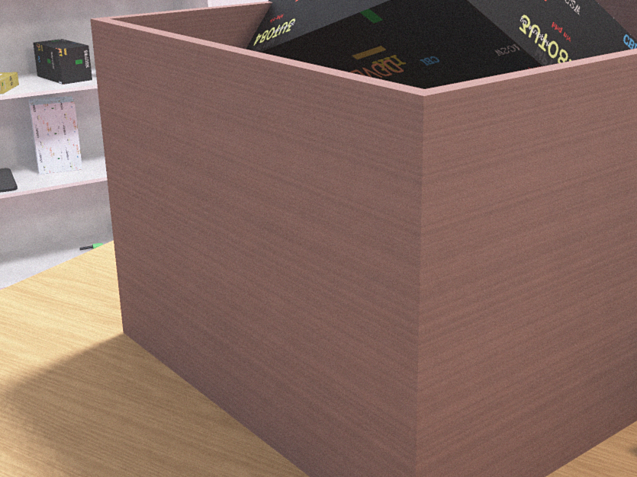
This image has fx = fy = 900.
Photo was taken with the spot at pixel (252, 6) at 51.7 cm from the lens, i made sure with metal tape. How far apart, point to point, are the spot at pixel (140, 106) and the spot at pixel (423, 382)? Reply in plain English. Straight-line distance, the spot at pixel (140, 106) to the spot at pixel (423, 382): 20.9 cm.
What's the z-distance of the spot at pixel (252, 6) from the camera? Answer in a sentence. The distance between the lens and the spot at pixel (252, 6) is 51.7 cm.
